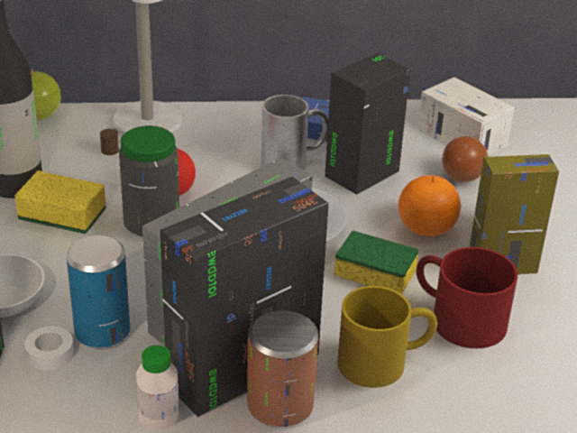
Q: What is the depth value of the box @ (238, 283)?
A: 113.3 cm
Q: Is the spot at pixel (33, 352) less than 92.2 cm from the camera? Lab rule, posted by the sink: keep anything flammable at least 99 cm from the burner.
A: nope
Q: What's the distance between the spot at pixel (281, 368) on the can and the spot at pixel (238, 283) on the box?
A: 9.9 cm
